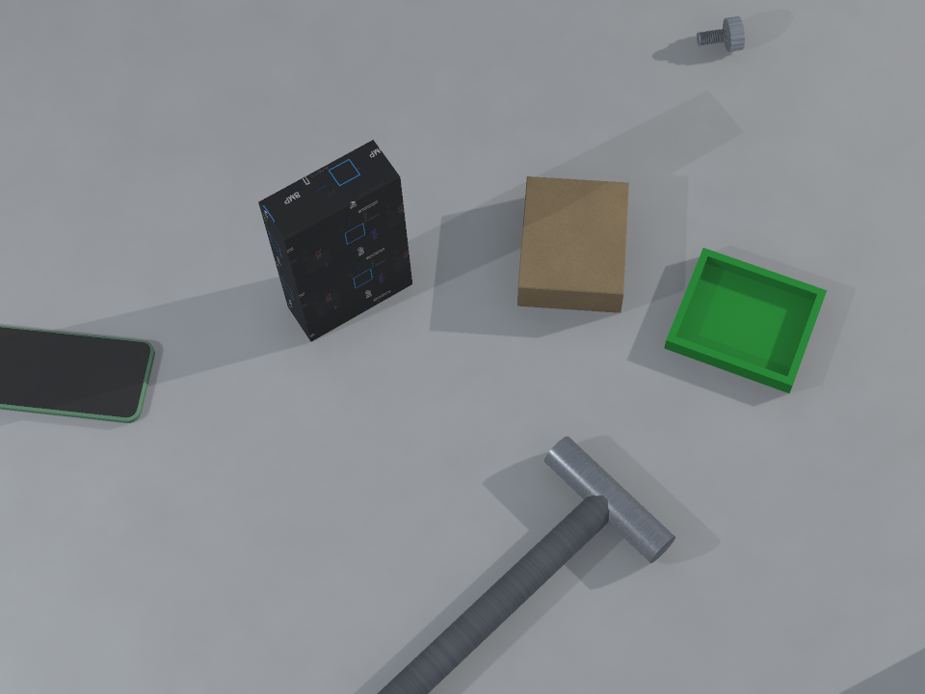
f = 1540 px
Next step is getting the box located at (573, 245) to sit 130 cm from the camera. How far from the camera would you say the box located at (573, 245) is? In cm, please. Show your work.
True span ≈ 8.2 cm
Edges: (521, 241), (625, 247)
Span in pixels = √((625 − 521)² + (247 − 241)²) = 104 px
Distance = focal length × true span / span in pixels = 1540 × 8.2 / 104 = 121.4 cm
